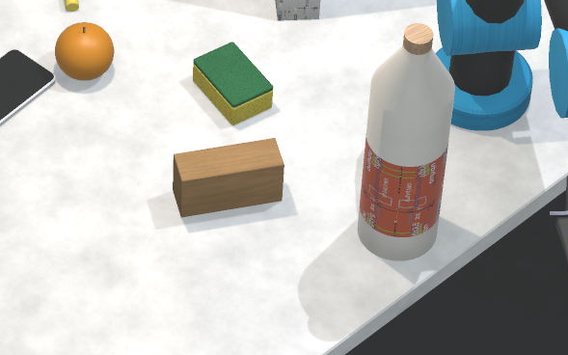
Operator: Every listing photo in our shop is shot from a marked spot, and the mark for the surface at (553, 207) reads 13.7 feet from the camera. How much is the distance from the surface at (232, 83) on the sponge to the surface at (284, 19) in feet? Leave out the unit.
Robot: 0.5
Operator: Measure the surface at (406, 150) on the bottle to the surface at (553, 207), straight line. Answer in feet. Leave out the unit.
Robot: 3.7
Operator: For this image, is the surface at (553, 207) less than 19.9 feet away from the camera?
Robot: Yes.
